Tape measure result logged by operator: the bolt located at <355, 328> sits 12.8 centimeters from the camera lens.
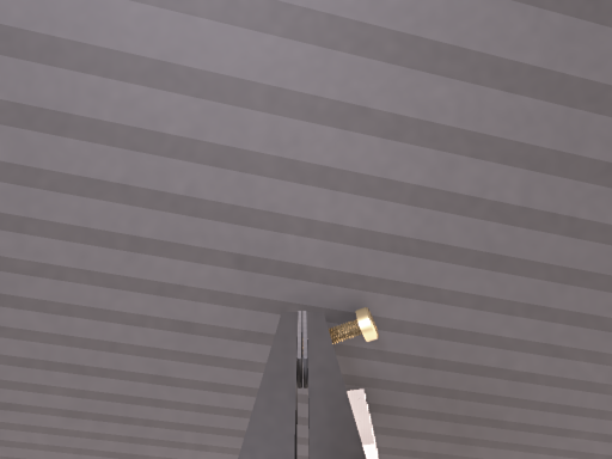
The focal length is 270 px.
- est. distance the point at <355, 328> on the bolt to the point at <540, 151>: 10.4 centimeters
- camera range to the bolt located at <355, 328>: 12.8 centimeters
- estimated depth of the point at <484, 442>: 18.8 centimeters
